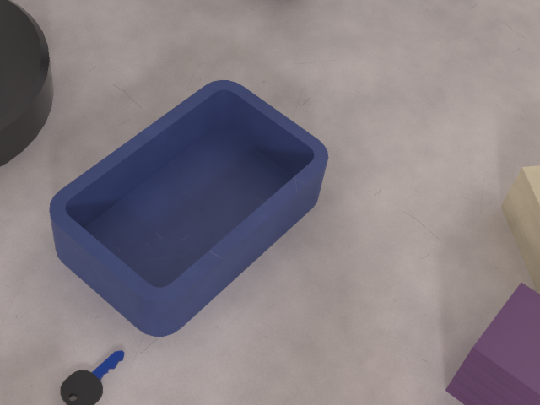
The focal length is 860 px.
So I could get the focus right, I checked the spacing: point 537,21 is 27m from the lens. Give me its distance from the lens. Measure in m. That 27m doesn't fit this picture. I'd estimate 0.613m.
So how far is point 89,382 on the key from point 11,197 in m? About 0.122m
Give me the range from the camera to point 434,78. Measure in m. About 0.567m
